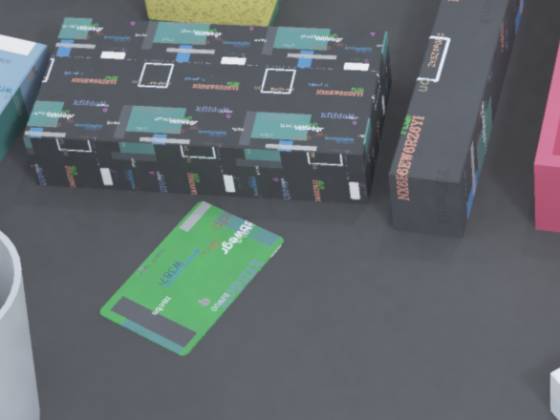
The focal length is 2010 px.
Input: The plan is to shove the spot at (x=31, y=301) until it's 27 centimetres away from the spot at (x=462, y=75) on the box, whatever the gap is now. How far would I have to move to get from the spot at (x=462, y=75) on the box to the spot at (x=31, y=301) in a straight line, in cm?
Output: 24.5 centimetres.
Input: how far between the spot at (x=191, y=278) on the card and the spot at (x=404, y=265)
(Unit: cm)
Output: 10.6 centimetres.
